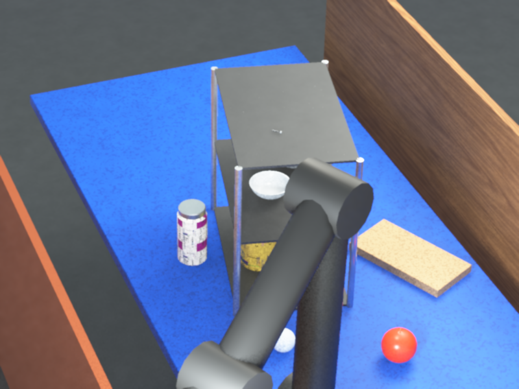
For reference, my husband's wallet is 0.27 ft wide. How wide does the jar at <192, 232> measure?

Measured across, the jar at <192, 232> comes to 0.2 ft.

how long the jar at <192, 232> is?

The longest visible dimension of the jar at <192, 232> is 0.5 ft.

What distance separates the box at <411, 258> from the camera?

Seen from the camera, the box at <411, 258> lies at a depth of 11.5 ft.

